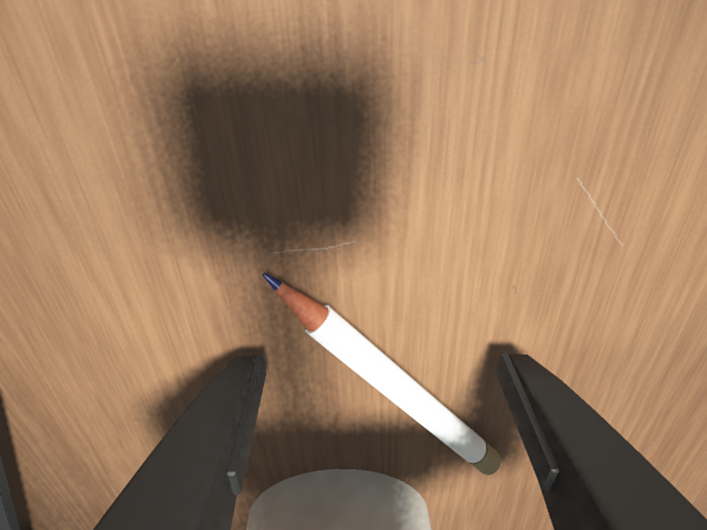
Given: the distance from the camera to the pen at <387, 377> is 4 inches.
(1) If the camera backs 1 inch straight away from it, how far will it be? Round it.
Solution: 5 inches
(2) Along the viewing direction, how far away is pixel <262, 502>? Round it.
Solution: 5 inches
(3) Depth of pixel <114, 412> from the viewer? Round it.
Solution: 5 inches
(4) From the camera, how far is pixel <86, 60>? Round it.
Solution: 3 inches
